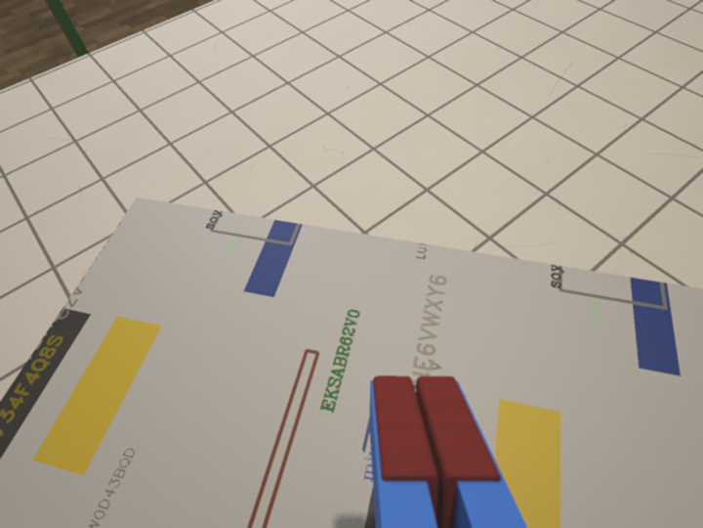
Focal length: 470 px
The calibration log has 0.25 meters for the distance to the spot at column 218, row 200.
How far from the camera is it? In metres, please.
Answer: 0.25 meters
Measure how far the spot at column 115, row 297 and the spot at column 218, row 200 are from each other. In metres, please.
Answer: ~0.07 meters
